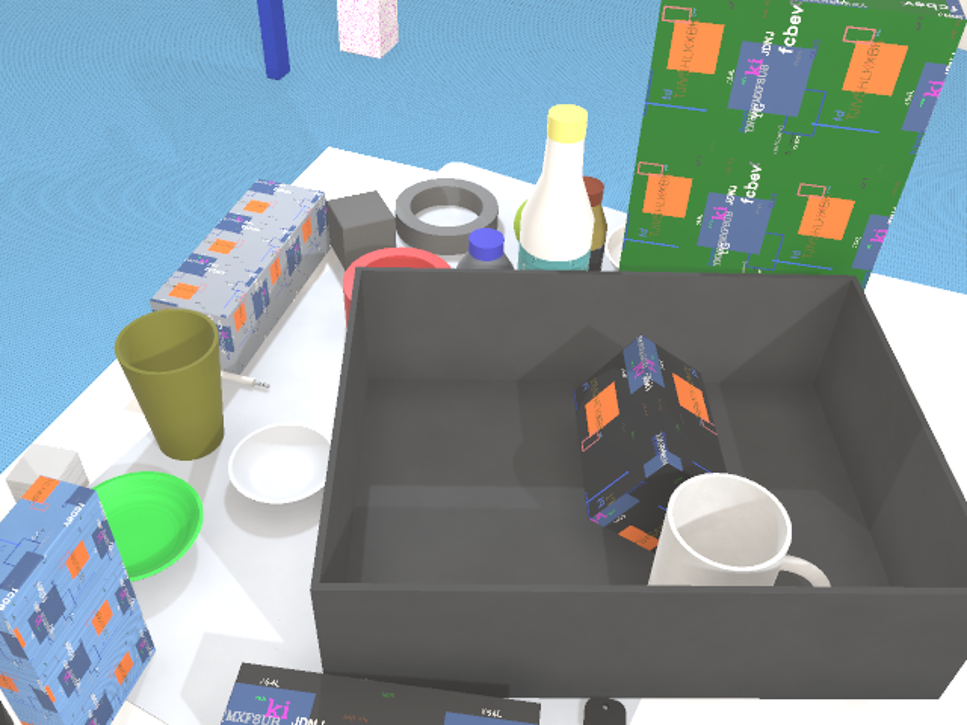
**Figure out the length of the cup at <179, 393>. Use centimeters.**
roughly 11.7 centimeters

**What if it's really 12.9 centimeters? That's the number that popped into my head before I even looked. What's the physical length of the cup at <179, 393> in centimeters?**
roughly 11.7 centimeters

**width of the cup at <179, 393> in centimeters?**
roughly 6.6 centimeters

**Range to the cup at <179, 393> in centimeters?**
roughly 70.1 centimeters

